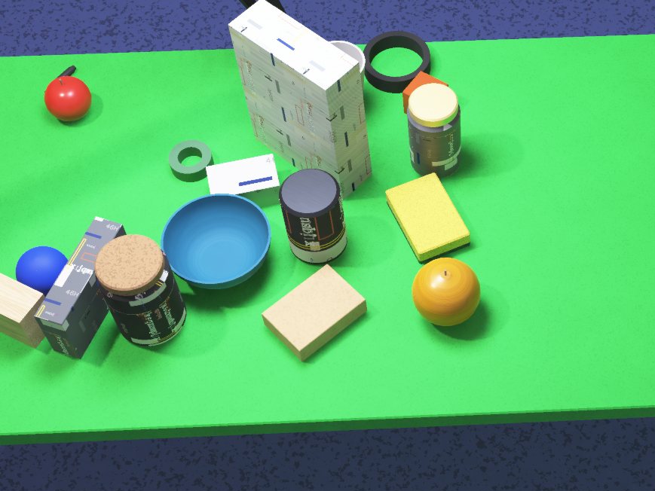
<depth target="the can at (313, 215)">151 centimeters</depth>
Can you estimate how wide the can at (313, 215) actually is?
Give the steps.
Distance from the camera: about 151.0 cm (as stated)
Edges: (284, 221), (343, 211)
Span in the image = sqrt((343 - 284)^2 + (221 - 211)^2) = 60 px
Focal length: about 1260 px
Real span = distance from the camera * span in the image / focal length = 151.0 * 60 / 1260 = 7.2 cm
